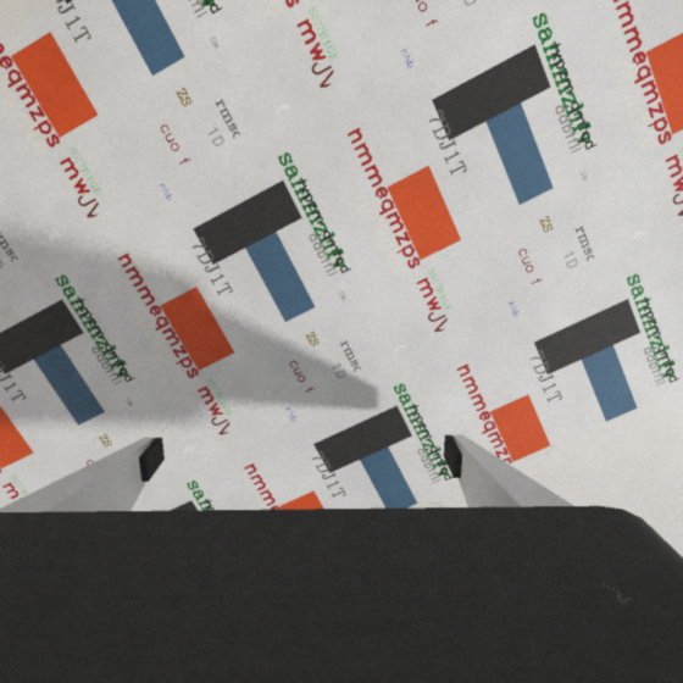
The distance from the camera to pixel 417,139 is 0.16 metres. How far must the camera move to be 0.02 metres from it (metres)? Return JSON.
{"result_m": 0.14}
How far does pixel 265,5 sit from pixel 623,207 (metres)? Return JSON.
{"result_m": 0.137}
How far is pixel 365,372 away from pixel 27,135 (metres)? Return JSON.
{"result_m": 0.143}
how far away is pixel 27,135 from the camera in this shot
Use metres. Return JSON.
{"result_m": 0.161}
